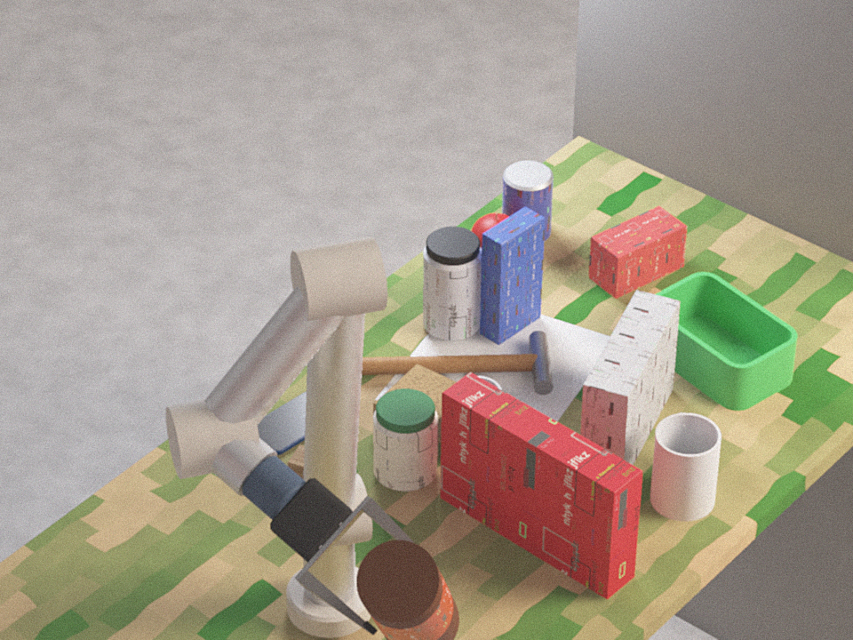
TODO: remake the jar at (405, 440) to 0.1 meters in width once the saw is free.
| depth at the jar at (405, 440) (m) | 3.58 |
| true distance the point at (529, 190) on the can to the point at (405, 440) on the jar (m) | 0.57 |
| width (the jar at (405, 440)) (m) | 0.08 |
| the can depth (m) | 4 |
